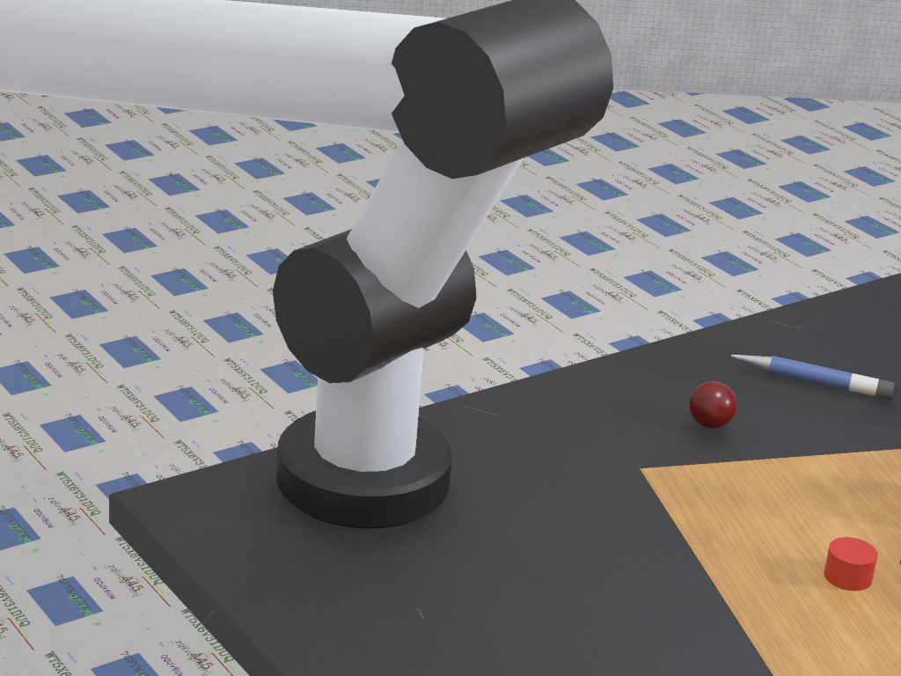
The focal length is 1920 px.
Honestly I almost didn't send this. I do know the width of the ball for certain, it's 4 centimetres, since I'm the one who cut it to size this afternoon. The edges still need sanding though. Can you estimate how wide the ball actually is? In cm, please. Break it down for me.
Real size ≈ 4.0 cm (from the question)
No estimate is needed, so the answer is 4.0 cm.
